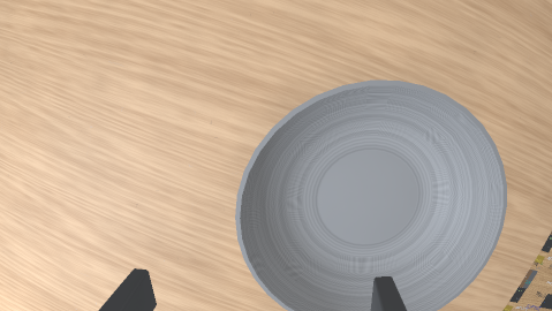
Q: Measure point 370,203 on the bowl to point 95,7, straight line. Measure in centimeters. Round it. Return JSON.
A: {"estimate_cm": 25}
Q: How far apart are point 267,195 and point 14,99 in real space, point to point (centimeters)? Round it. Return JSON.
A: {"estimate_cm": 24}
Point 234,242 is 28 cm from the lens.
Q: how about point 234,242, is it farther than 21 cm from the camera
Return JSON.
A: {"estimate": true}
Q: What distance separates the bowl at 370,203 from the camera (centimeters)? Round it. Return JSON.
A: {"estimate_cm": 26}
